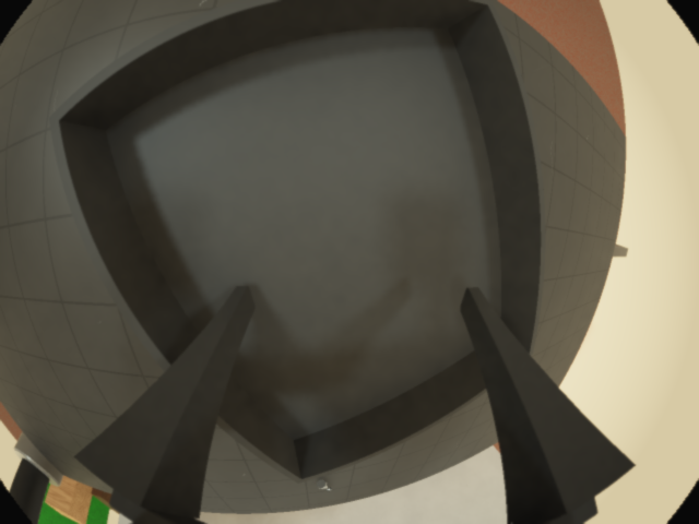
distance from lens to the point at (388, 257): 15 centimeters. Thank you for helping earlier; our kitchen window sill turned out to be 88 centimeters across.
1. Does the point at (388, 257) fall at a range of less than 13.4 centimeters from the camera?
Nope.
